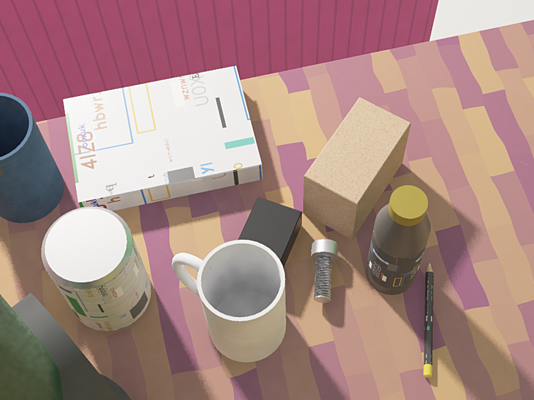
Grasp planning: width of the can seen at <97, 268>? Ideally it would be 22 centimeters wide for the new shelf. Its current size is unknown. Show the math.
Distance from the camera ≈ 68.8 cm
Endpoints: (58, 289), (136, 249)
Span in pixels = sqrt((136 - 58)^2 + (289 - 249)^2) = 88 px
Focal length ≈ 840 px
True span = distance from the camera * span in pixels / focal length = 68.8 * 88 / 840 = 7.2 cm
